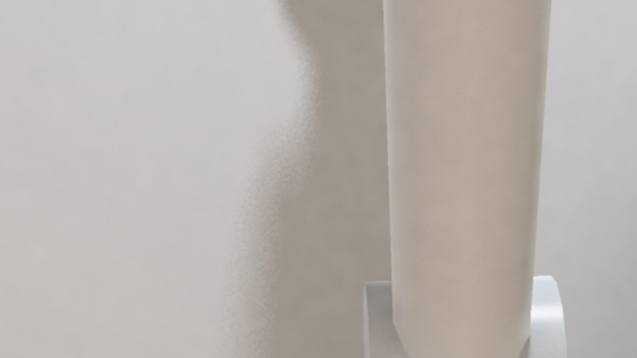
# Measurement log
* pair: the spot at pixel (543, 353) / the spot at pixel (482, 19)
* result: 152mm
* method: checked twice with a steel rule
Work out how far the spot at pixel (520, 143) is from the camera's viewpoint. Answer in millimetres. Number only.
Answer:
465
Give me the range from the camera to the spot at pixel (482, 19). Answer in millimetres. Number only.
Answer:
424
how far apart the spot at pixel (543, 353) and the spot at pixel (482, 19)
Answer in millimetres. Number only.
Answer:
152
